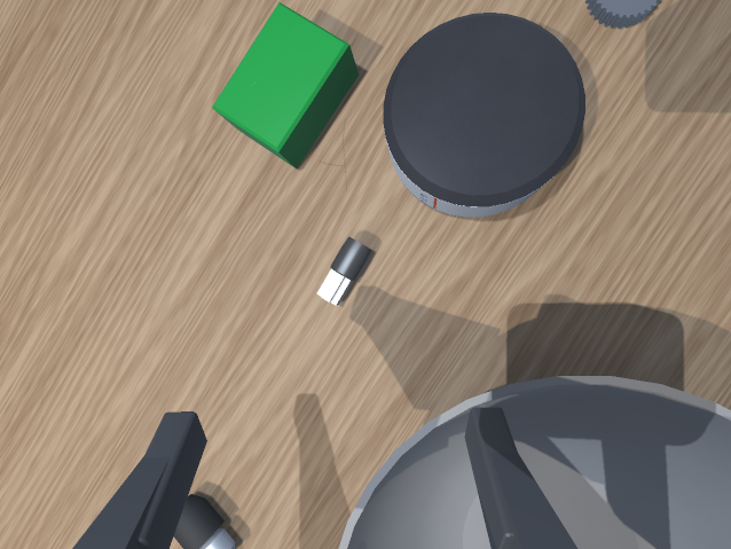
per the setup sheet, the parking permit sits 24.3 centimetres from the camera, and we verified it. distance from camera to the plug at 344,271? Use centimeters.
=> 19.7 centimetres.
